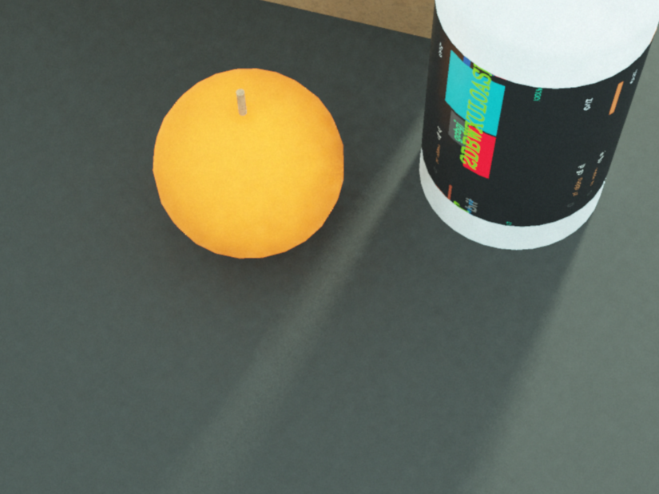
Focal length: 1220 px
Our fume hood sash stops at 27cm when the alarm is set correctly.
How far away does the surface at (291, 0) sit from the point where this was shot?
approx. 45.8cm
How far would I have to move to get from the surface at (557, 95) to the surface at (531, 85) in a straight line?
approx. 0.8cm
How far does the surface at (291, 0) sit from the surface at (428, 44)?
approx. 5.5cm
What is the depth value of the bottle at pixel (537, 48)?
approx. 31.7cm
